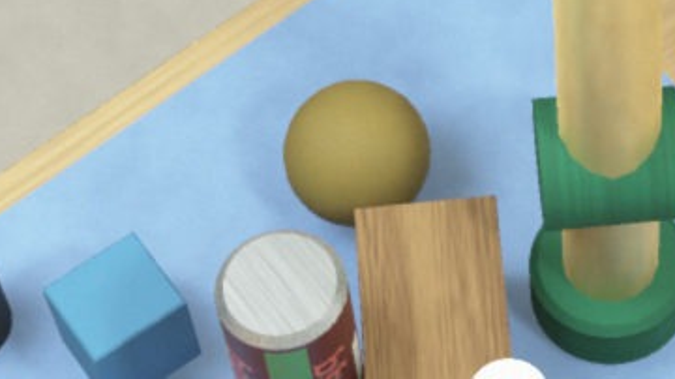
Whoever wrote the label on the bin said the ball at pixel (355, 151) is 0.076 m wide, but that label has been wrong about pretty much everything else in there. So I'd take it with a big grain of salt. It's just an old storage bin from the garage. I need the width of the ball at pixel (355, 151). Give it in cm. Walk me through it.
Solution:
Depth: about 116.7 cm
Edges: (288, 177), (423, 121)
Apparent size = sqrt((423 - 288)^2 + (177 - 121)^2) = 146 px
Focal length: about 2620 px
True size = depth * apparent size / focal length = 116.7 * 146 / 2620 = 6.5 cm
